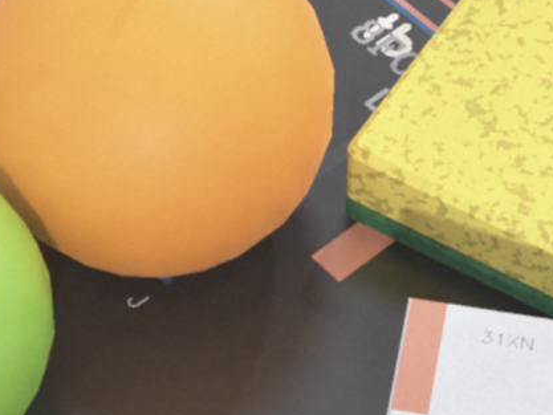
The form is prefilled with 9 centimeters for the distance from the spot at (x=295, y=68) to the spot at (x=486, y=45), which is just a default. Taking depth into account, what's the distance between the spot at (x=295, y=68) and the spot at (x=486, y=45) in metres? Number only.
0.066

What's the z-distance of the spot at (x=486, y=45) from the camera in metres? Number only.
0.532

